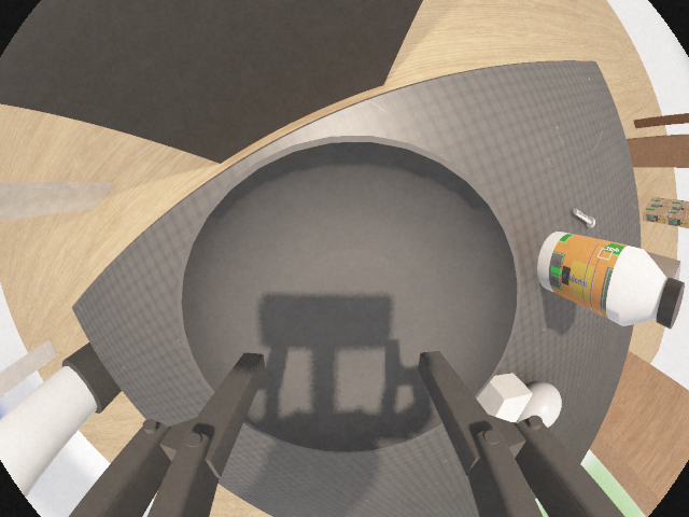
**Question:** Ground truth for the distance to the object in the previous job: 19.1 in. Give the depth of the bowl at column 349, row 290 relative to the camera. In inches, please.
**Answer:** It's 6.4 in away.

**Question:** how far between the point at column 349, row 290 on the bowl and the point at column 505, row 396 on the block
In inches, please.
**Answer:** roughly 6.6 in

